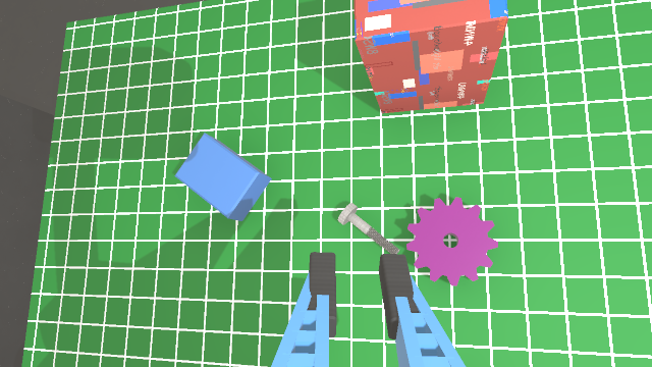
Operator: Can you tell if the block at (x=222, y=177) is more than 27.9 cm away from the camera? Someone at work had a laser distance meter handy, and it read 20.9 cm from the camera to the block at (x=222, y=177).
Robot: No
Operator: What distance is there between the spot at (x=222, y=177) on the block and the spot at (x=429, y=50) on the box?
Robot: 11.5 cm
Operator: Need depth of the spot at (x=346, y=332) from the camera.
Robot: 19.8 cm
